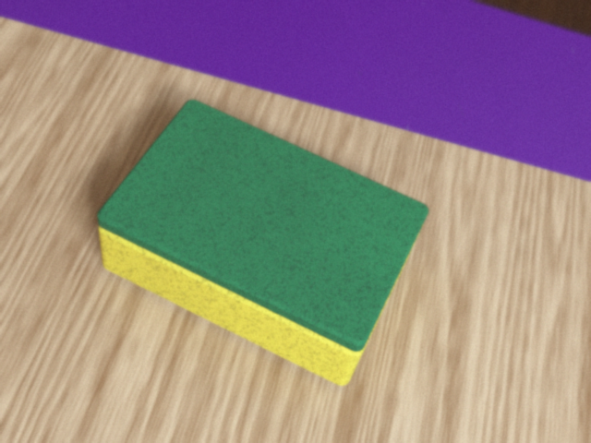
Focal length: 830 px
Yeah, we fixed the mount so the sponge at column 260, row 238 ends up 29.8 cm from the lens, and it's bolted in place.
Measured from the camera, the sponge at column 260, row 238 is 29.8 cm away.
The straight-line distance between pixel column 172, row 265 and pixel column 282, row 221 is 4.3 cm.
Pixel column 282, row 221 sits 30.3 cm from the camera.
